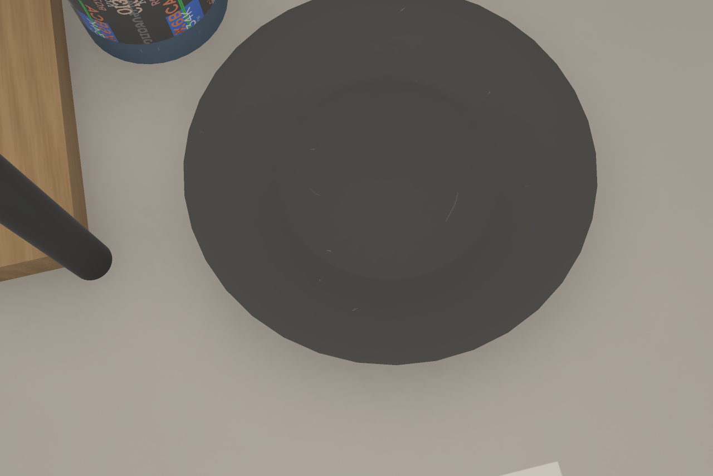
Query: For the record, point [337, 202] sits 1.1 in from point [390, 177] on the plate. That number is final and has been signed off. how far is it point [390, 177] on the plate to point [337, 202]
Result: 1.1 in, going by the figure you gave.
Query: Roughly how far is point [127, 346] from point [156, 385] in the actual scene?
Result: It comes to 0.9 in.
